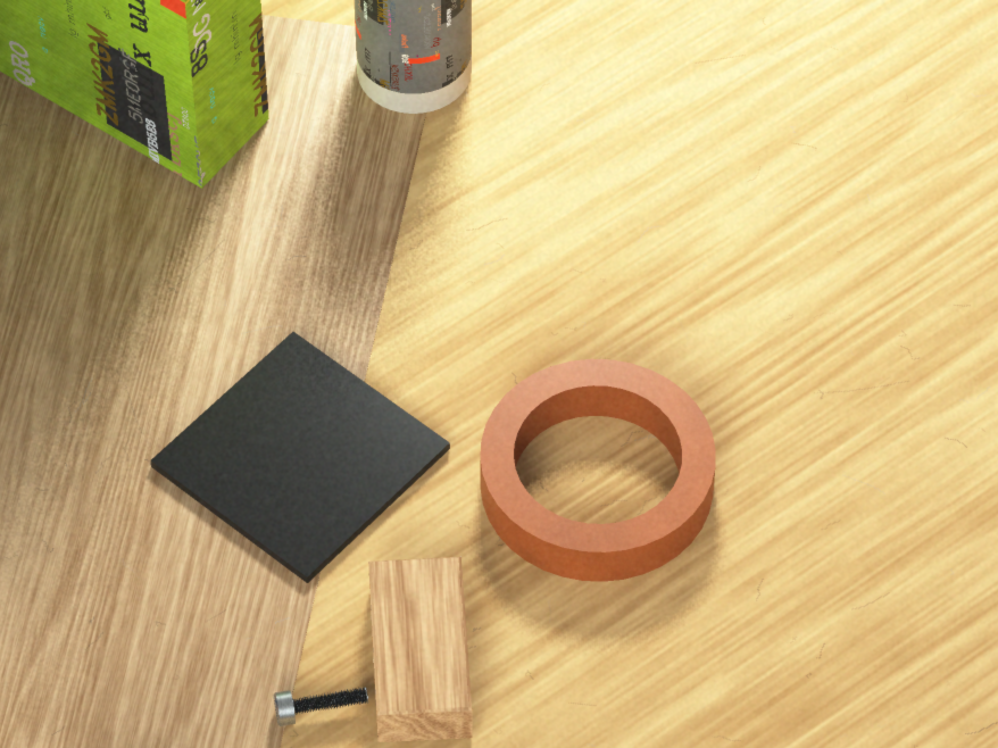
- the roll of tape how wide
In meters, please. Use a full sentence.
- In reality, the roll of tape is 0.11 m wide.
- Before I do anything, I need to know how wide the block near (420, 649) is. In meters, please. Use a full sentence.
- In reality, the block near (420, 649) is 0.04 m wide.
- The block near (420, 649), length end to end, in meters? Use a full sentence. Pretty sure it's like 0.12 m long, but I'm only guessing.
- The true length of the block near (420, 649), not its pixel size, is 0.08 m.
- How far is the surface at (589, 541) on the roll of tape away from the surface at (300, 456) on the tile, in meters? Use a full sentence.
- From the surface at (589, 541) on the roll of tape to the surface at (300, 456) on the tile it is 0.14 m.
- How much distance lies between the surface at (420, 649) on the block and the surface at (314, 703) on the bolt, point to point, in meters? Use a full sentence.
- The straight-line distance between the surface at (420, 649) on the block and the surface at (314, 703) on the bolt is 0.05 m.
